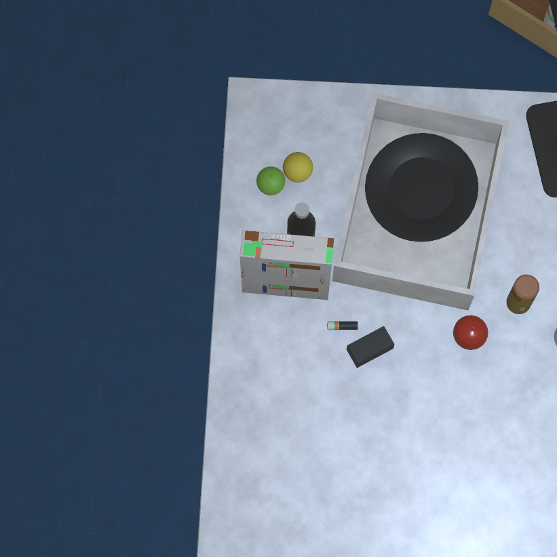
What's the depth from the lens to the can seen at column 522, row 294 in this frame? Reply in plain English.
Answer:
The can seen at column 522, row 294 has a depth from the camera of 3.59 m.
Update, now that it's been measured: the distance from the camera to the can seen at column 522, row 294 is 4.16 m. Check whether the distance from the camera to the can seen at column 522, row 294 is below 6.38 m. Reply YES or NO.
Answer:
YES
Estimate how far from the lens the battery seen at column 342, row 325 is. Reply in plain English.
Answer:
The range from the camera to the battery seen at column 342, row 325 is 4.28 m.
